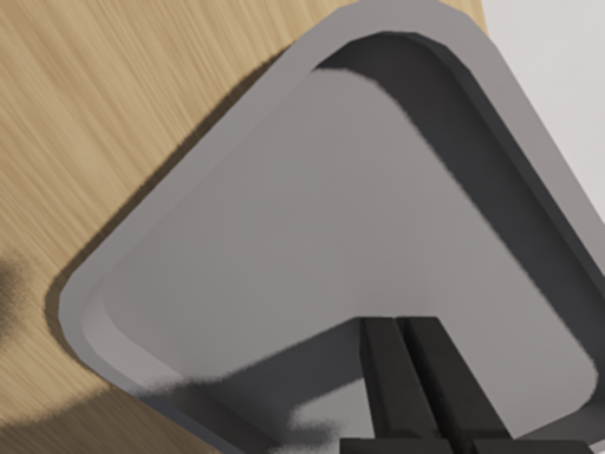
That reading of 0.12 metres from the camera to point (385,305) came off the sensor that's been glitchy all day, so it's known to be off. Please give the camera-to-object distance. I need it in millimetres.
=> About 128mm.
